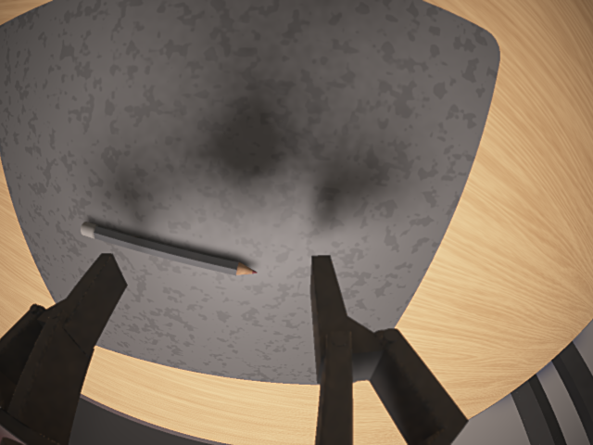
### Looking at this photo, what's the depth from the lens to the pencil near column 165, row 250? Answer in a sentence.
The camera sees the pencil near column 165, row 250 at a depth of 13 cm.

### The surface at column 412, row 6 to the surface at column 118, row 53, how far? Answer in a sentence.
A straight line from the surface at column 412, row 6 to the surface at column 118, row 53 would be 13 cm long.

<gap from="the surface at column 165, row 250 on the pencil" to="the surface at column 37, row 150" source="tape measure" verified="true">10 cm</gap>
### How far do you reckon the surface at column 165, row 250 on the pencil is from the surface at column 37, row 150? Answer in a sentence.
A straight line from the surface at column 165, row 250 on the pencil to the surface at column 37, row 150 would be 10 cm long.

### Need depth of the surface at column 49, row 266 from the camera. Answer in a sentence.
The depth of the surface at column 49, row 266 is 14 cm.

